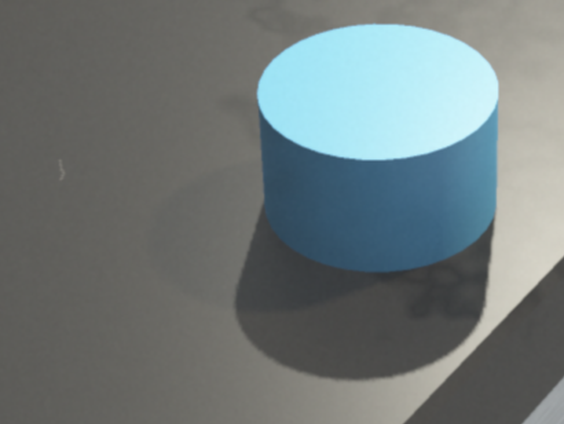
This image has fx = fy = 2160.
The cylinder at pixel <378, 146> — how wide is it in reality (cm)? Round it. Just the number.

4

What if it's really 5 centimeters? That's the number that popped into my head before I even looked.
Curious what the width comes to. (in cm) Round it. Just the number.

4

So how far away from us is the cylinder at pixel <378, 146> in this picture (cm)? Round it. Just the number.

37

